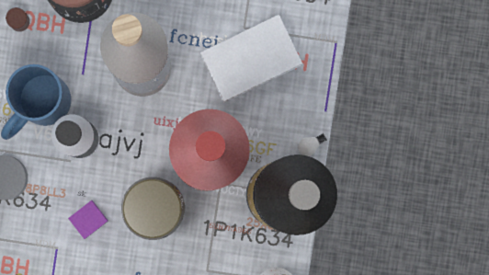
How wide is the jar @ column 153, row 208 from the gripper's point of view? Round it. ~0.08 m
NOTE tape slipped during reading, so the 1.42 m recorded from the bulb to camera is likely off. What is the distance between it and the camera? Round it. ~1.29 m
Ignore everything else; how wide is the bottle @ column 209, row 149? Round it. ~0.09 m
